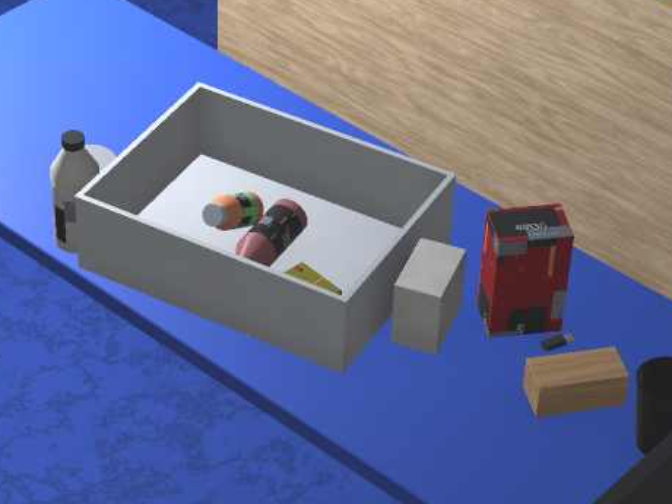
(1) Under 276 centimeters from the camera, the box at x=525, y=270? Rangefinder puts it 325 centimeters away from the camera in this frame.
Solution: Nope
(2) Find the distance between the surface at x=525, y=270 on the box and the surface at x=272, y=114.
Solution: 56 centimeters
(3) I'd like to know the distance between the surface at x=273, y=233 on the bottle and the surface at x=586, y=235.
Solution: 90 centimeters
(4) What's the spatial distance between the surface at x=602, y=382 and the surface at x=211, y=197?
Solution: 80 centimeters
